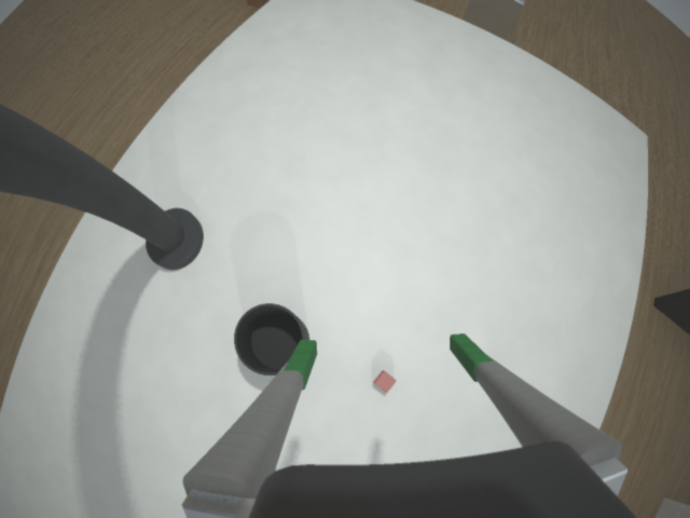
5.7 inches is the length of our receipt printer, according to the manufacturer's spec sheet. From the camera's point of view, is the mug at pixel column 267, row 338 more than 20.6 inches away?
no

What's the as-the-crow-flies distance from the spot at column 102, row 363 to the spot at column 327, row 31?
Around 28.1 inches.

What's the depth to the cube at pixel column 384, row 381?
Roughly 16.1 inches from the viewpoint.

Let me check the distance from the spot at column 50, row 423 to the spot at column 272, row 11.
Just about 35.7 inches.

